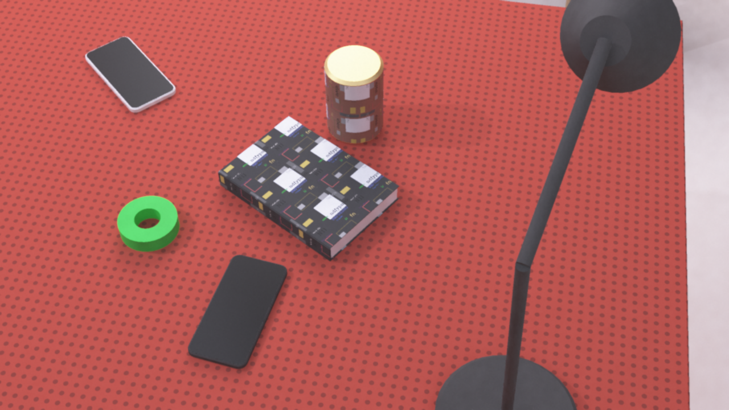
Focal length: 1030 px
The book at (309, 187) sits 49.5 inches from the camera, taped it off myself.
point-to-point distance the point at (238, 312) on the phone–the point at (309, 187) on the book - 7.4 inches.
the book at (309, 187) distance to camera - 49.5 inches.
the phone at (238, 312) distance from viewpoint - 45.6 inches.
